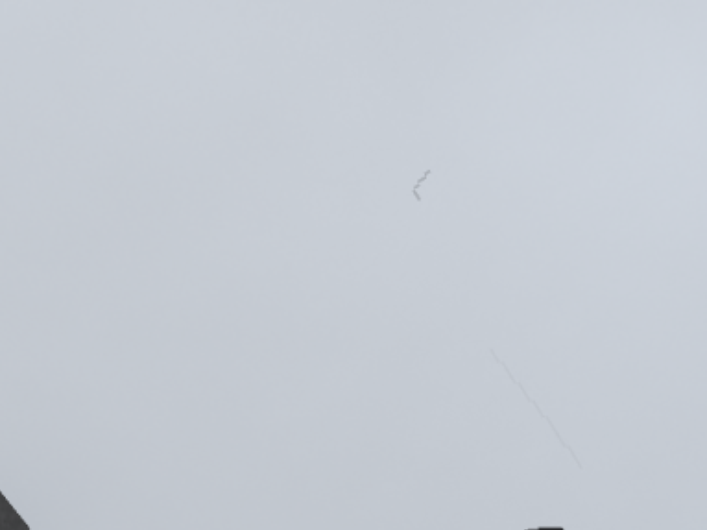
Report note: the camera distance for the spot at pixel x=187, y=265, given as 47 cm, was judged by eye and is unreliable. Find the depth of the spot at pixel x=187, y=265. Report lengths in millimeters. 118mm
